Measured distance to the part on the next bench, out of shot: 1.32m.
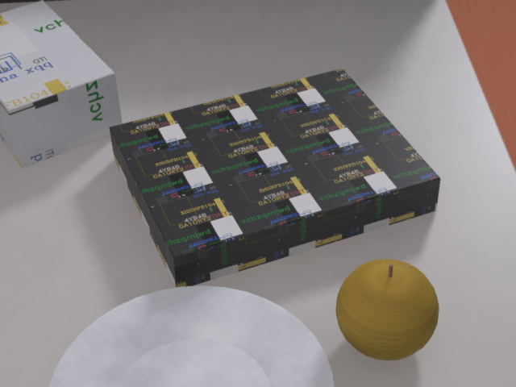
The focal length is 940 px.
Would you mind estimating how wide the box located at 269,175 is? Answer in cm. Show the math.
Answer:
Depth: about 77.0 cm
Edges: (138, 210), (397, 130)
Apparent span = sqrt((397 - 138)^2 + (210 - 130)^2) = 271 px
Real span = depth * apparent span / focal length = 77.0 * 271 / 940 = 22.2 cm
